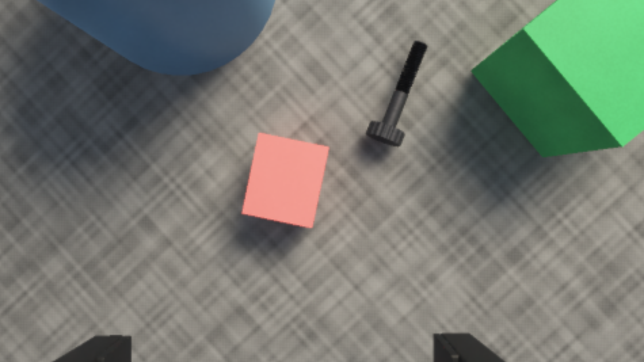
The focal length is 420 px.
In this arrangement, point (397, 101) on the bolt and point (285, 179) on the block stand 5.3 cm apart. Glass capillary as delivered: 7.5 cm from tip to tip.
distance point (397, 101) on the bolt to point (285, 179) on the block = 5.3 cm.
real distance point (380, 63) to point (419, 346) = 11.5 cm.
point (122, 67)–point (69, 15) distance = 5.7 cm.
